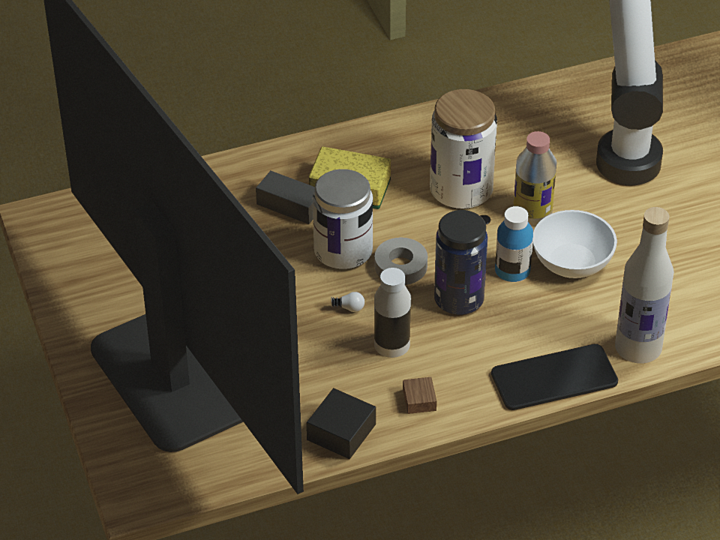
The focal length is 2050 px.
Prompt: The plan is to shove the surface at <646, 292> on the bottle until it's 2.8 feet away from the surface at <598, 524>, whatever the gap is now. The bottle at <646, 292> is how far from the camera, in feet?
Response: 8.2 feet

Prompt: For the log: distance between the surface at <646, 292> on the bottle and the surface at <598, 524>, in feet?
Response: 2.9 feet

